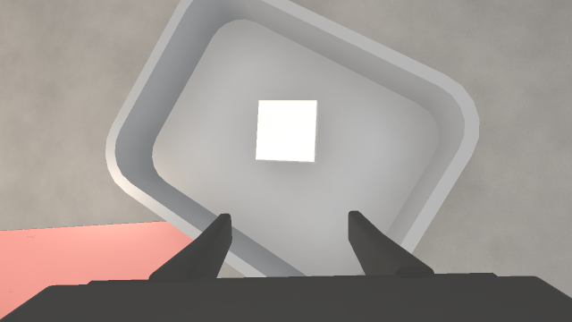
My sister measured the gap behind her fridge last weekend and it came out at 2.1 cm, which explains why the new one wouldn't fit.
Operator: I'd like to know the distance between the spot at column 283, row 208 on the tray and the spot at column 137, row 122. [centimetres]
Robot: 12.5 cm
